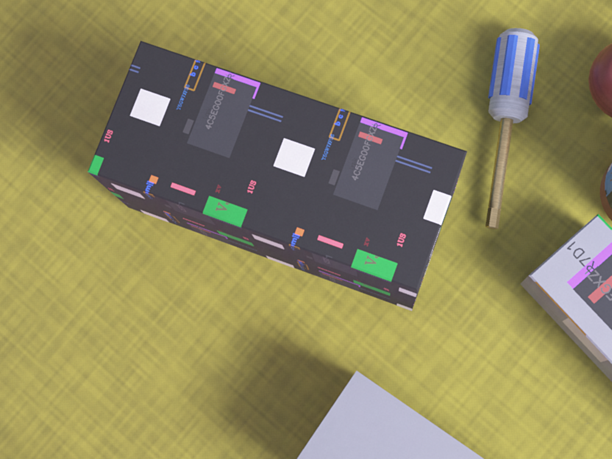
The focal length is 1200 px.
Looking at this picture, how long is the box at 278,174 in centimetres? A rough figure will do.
16 cm
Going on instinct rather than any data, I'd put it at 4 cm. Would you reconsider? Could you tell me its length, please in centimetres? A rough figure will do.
16 cm
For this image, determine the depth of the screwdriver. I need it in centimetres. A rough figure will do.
61 cm
